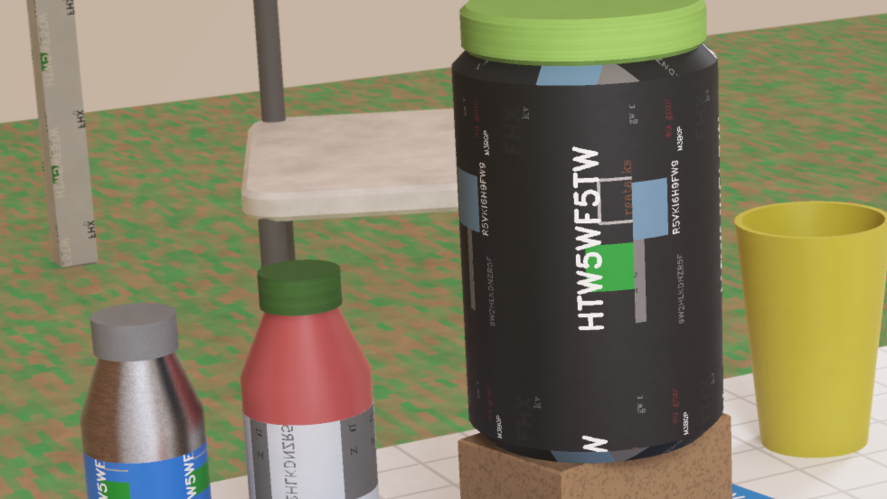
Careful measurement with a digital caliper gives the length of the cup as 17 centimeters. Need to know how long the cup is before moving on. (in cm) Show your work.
Physical size ≈ 17.0 cm (from the question)
No estimate is needed, so the answer is 17.0 cm.
